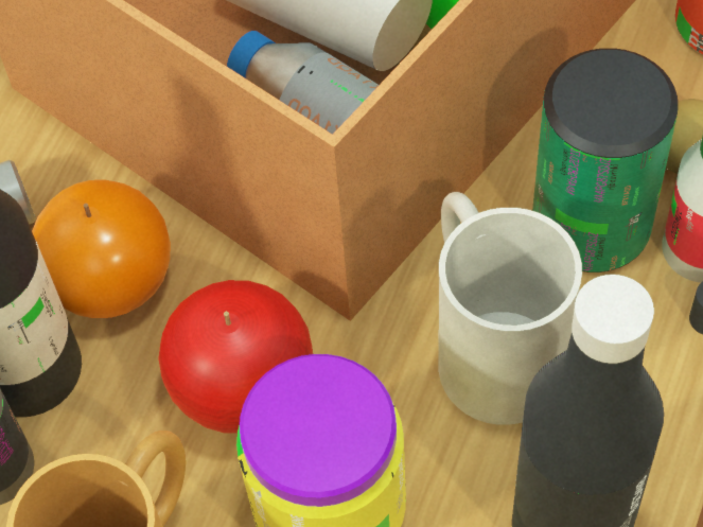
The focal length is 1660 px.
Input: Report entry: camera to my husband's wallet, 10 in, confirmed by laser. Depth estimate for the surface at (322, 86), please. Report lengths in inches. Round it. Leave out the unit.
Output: 36
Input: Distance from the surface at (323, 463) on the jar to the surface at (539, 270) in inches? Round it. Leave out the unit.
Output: 7
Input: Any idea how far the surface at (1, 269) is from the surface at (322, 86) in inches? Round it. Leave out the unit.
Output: 9
